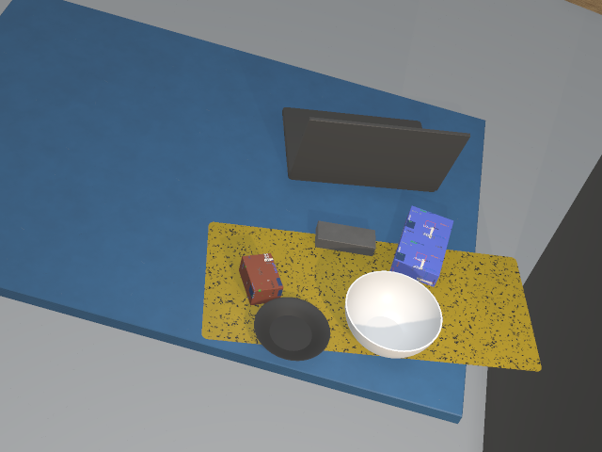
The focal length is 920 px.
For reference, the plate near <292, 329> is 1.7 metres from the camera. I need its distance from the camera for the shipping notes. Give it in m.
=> 1.7 metres
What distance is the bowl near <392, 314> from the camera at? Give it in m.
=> 1.8 metres
